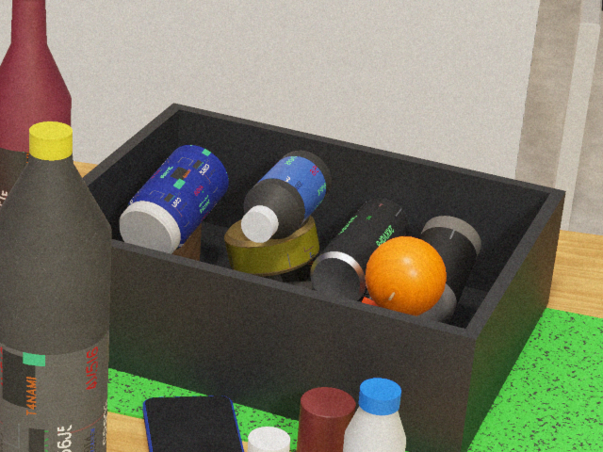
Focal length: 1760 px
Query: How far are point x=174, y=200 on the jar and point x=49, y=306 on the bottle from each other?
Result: 0.35 metres
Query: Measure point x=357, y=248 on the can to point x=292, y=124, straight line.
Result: 1.15 metres
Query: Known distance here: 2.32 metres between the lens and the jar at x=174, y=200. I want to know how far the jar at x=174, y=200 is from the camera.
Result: 2.32 metres
